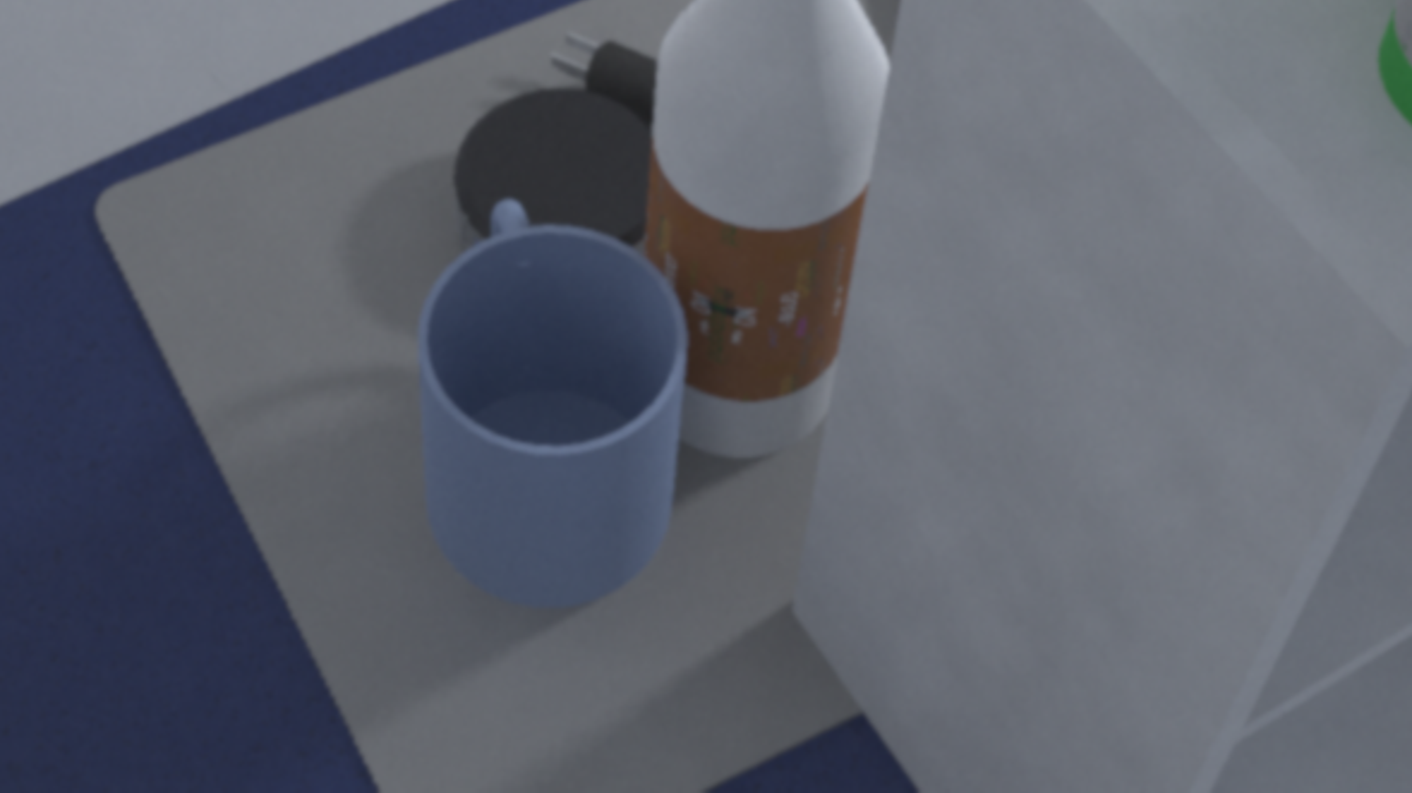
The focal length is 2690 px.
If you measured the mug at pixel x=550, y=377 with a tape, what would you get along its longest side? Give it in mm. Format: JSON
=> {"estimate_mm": 138}
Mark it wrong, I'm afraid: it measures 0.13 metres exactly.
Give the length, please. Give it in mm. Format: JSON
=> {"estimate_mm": 130}
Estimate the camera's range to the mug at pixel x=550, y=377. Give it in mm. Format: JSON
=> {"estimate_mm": 950}
